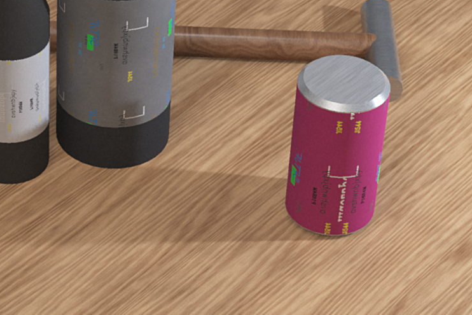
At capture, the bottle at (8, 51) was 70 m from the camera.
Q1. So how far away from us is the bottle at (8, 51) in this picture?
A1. About 1.4 m, going by the photo. Is 70 m a typo?

